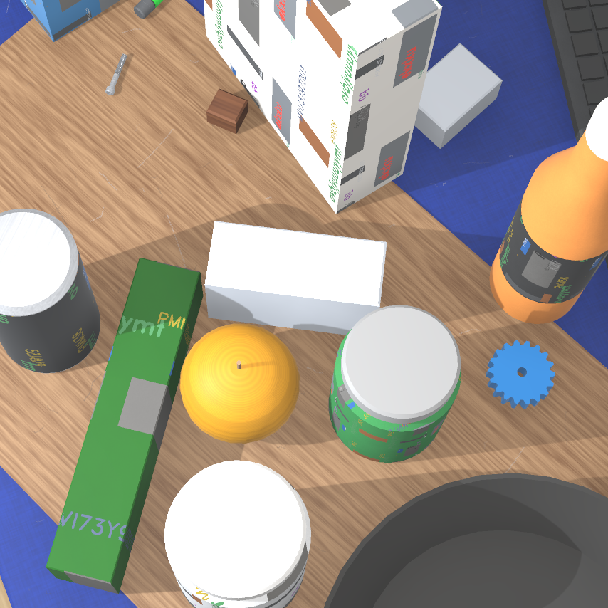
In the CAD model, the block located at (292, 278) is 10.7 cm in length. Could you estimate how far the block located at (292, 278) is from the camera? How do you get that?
Actual size ≈ 10.7 cm (as stated)
Edges: (207, 269), (381, 290)
Apparent size = √((381 − 207)² + (290 − 269)²) = 175 px
Focal length ≈ 1350 px
Distance = focal length × actual size / apparent size = 1350 × 10.7 / 175 = 82.5 cm
